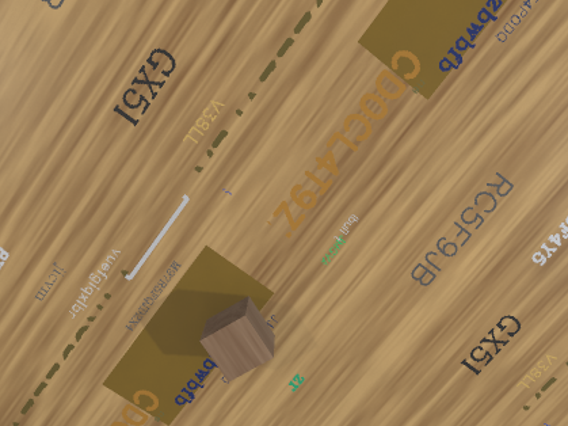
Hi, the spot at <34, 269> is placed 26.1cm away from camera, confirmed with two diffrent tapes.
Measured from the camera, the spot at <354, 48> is 23.9cm away.
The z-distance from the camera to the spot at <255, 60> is 24.1cm.
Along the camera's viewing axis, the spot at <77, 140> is 24.8cm out.
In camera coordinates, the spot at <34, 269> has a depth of 26.1cm.
